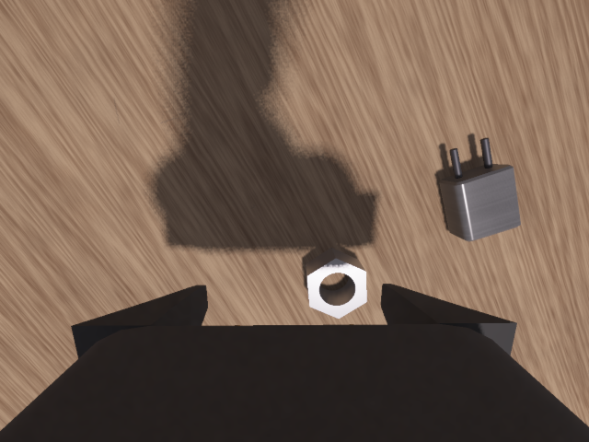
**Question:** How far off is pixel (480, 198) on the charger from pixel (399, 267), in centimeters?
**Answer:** approximately 6.8 cm

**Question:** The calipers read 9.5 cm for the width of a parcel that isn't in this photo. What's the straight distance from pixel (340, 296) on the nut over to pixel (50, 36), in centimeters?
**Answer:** approximately 24.2 cm

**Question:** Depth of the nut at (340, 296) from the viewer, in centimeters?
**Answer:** approximately 18.5 cm

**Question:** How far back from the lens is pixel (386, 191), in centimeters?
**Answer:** approximately 17.7 cm

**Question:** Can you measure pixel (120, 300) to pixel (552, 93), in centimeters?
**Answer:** approximately 32.6 cm

